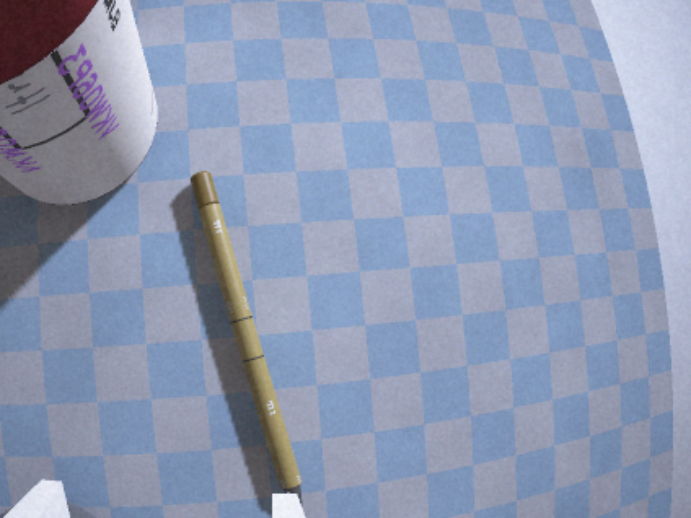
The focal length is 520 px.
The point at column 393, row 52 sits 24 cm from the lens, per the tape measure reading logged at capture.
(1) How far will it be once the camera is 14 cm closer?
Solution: It works out to 10 cm.
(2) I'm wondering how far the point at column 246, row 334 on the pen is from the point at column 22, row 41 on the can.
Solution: It comes to 13.2 cm.
